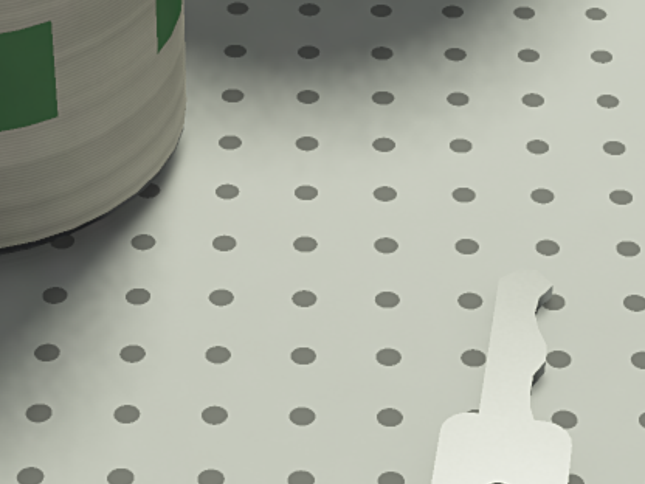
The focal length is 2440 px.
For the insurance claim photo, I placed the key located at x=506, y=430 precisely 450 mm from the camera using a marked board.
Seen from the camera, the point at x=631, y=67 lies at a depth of 543 mm.
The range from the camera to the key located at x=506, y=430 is 450 mm.
